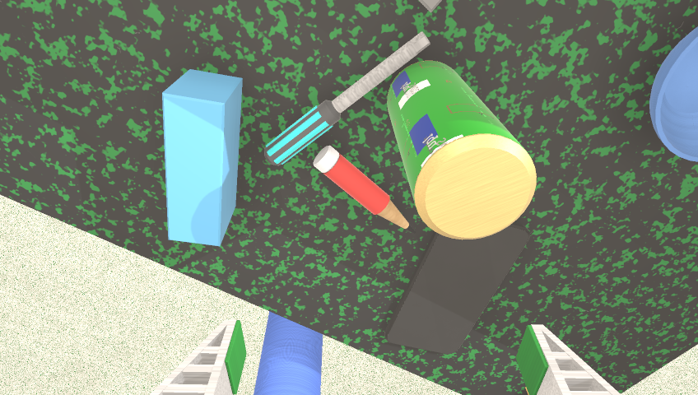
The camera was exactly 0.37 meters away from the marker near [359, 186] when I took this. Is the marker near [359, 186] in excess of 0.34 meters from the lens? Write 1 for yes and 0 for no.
1

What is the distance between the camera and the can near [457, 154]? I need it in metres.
Approximately 0.21 meters.

